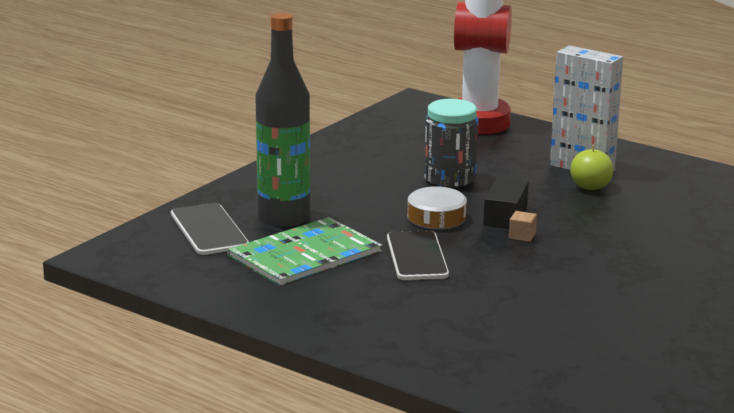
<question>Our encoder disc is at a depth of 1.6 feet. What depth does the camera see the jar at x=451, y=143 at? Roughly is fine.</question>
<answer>8 feet.</answer>
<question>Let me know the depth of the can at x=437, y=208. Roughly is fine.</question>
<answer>8 feet.</answer>
